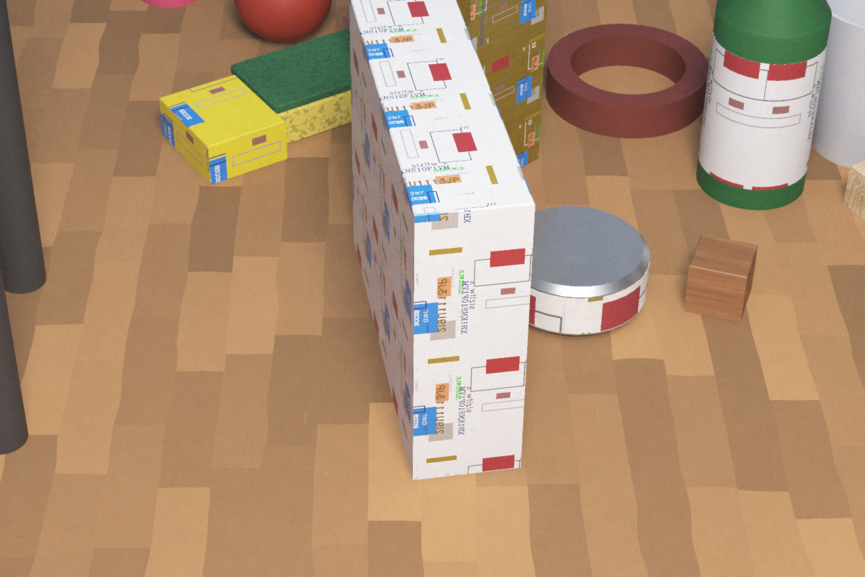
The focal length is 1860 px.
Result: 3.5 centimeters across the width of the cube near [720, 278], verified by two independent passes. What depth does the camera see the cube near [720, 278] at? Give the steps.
Real span ≈ 3.5 cm (as stated)
Edges: (688, 271), (751, 284)
Apparent span = √((751 − 688)² + (284 − 271)²) = 64 px
Depth = focal length × real span ÷ apparent span = 1860 × 3.5 ÷ 64 = 101.7 cm
